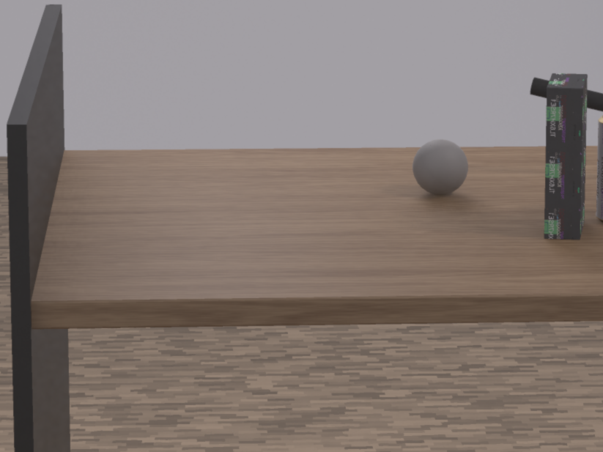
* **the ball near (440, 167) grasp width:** 0.07 meters
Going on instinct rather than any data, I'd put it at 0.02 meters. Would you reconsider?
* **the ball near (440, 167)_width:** 0.07 meters
